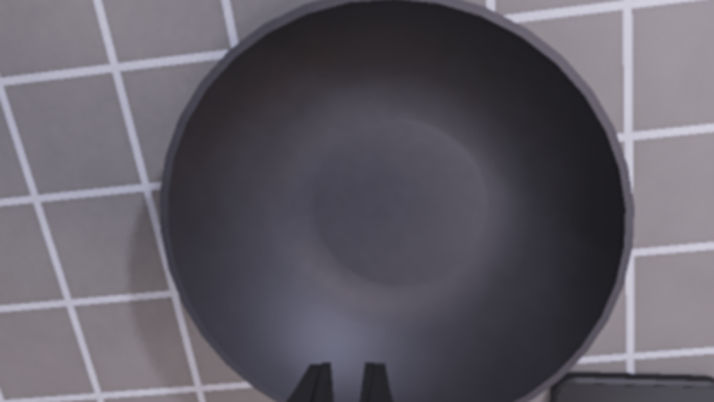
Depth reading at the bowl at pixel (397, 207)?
roughly 27.2 centimeters
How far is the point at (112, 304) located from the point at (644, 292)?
roughly 23.6 centimeters
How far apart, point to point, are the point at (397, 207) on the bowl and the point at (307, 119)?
roughly 5.1 centimeters
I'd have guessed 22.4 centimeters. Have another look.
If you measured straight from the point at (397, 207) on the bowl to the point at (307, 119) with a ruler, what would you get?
roughly 5.1 centimeters
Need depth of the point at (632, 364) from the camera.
roughly 28.5 centimeters
